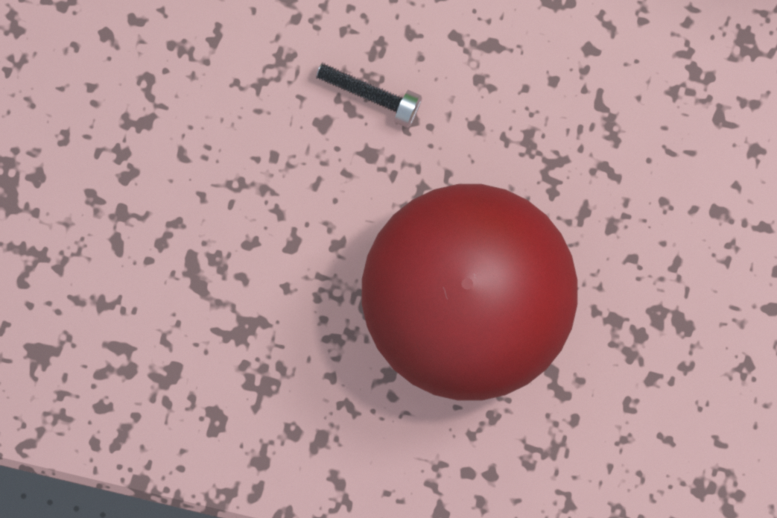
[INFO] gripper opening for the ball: 2.2 inches
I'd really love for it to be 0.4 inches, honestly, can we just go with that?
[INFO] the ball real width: 2.2 inches
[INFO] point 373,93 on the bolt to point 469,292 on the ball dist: 3.2 inches
